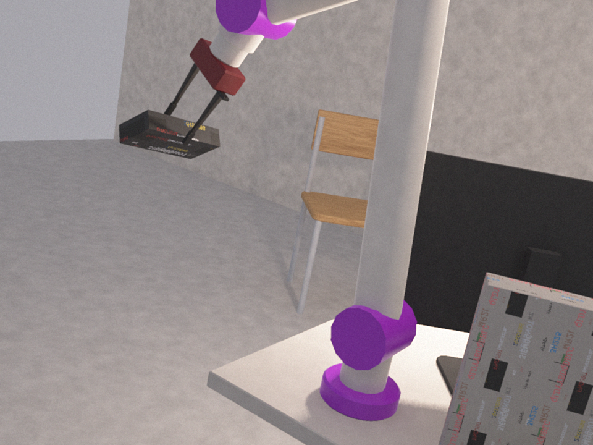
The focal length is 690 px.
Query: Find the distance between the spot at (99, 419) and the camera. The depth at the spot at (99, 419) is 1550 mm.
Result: 1550 mm
